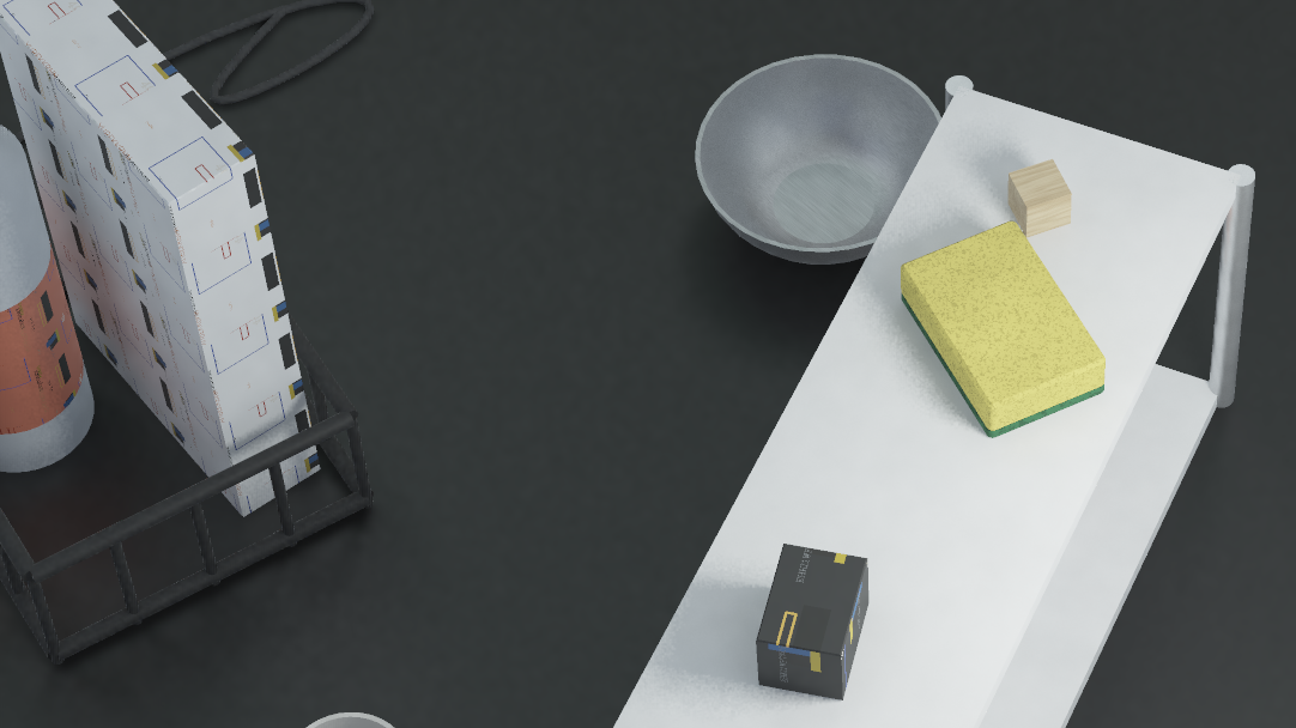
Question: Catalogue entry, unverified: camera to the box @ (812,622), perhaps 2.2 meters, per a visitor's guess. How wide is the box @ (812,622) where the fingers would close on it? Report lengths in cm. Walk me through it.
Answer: Distance ≈ 221.1 cm
Edge pixels: (765, 609), (860, 633)
Span in the image = sqrt((860 - 765)^2 + (633 - 609)^2) = 98 px
Focal length ≈ 4280 px
Real span = distance * span in the image / focal length = 221.1 * 98 / 4280 = 5.1 cm
